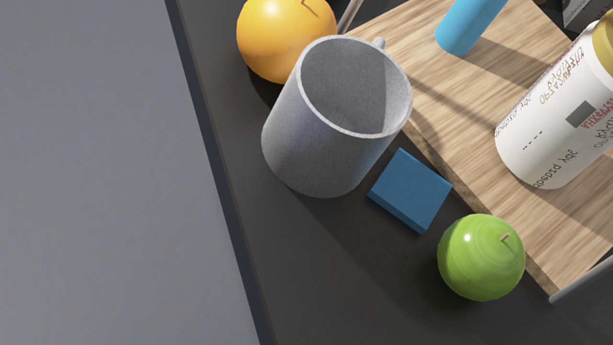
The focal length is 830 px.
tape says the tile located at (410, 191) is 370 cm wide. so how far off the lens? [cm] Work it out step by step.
370 cm can't be right, so I'll go by the picture.
Real size ≈ 5.2 cm
Endpoints: (383, 171), (437, 210)
Size in pixels = √((437 − 383)² + (210 − 171)²) = 67 px
Depth = focal length × real size / size in pixels = 830 × 5.2 / 67 = 64.4 cm
